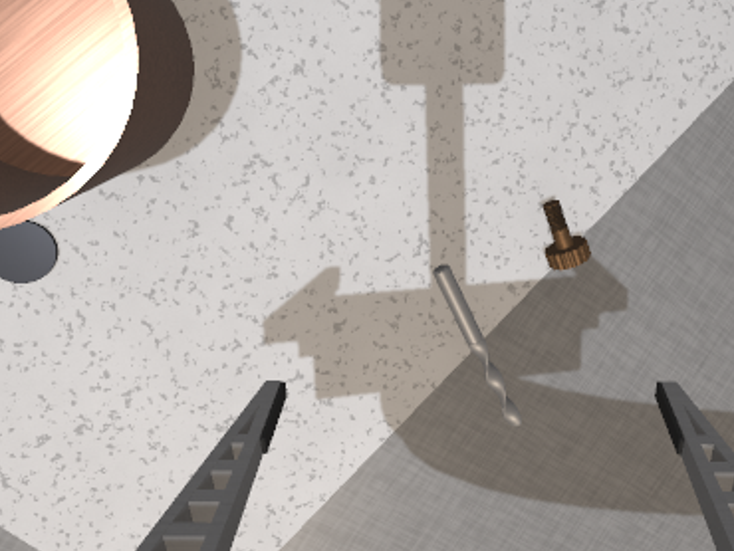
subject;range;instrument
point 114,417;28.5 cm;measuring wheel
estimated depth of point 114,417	28.5 cm
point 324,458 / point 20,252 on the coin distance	14.7 cm
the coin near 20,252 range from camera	26.1 cm
